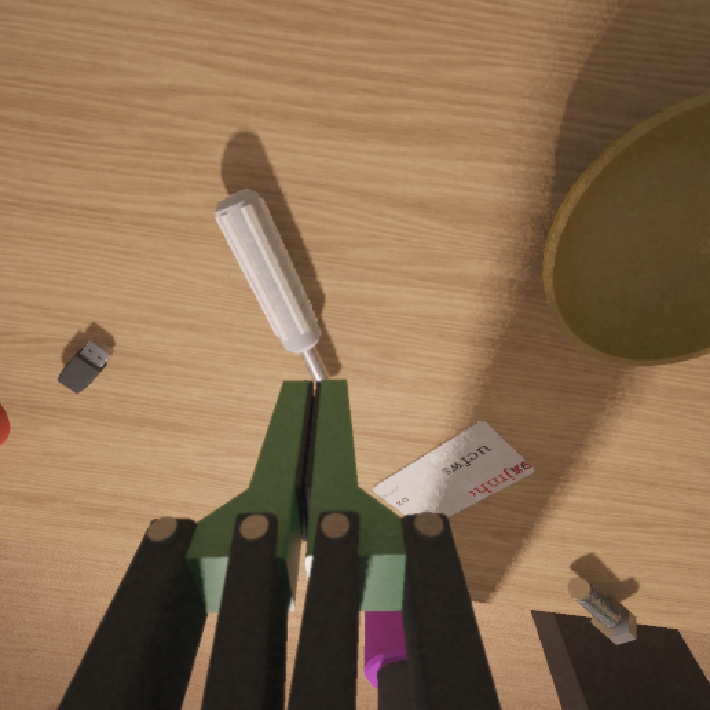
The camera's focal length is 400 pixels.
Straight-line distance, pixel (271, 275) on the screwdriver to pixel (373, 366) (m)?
~0.075 meters
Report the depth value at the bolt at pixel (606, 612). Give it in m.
The bolt at pixel (606, 612) sits about 0.29 meters away.
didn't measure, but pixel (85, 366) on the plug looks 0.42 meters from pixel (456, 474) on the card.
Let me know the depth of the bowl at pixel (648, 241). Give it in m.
The bowl at pixel (648, 241) sits about 0.172 meters away.
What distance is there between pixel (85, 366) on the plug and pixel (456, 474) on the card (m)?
Somewhere around 0.219 meters.
